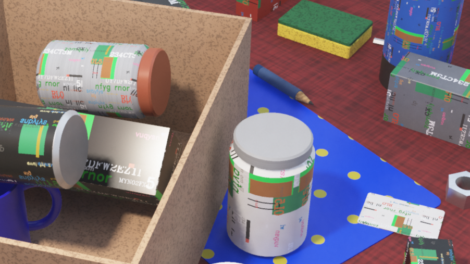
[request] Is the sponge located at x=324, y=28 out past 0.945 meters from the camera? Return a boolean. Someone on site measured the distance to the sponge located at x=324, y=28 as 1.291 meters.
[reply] True.
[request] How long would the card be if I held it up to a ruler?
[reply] It's 0.085 meters long.
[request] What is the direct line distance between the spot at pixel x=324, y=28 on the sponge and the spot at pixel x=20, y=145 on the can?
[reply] Straight line: 0.577 meters.
